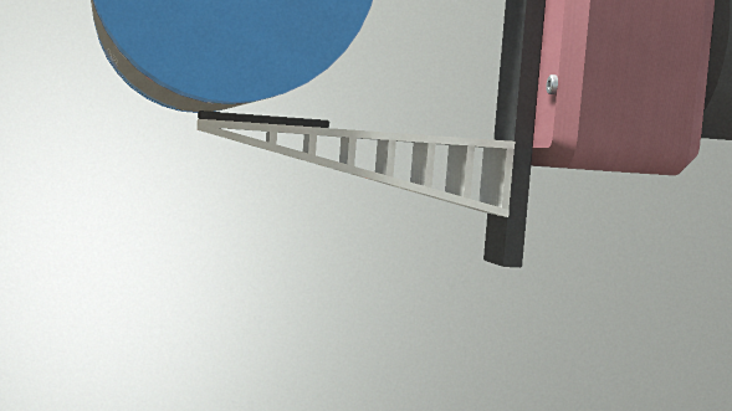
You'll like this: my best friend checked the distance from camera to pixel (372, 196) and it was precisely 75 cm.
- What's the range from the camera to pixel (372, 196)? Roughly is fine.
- The depth is 75 cm.
